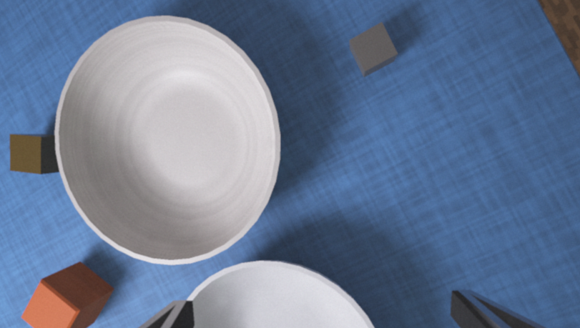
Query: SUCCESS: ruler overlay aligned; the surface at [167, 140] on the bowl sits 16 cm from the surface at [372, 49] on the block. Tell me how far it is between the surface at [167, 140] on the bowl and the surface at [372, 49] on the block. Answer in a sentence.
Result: Between the surface at [167, 140] on the bowl and the surface at [372, 49] on the block, the distance is 16 cm.
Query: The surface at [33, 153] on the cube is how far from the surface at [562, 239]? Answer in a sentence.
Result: The surface at [33, 153] on the cube and the surface at [562, 239] are 36.9 cm apart.
